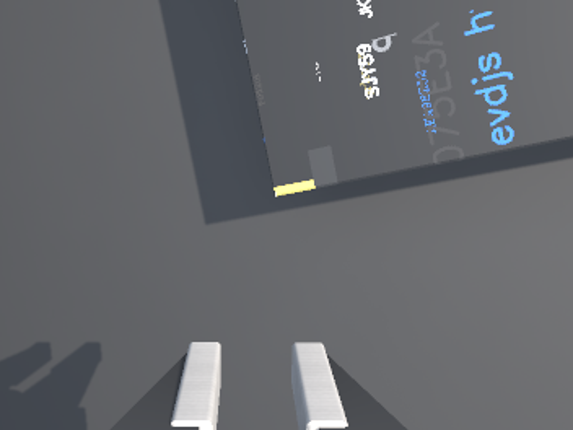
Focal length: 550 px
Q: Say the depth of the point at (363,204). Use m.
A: 0.243
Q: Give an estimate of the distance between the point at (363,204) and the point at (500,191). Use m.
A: 0.055
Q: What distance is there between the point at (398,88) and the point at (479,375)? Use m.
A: 0.128
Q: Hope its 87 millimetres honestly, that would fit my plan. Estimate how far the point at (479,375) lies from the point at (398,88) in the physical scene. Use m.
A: 0.128
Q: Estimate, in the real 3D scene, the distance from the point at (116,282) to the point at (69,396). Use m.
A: 0.08
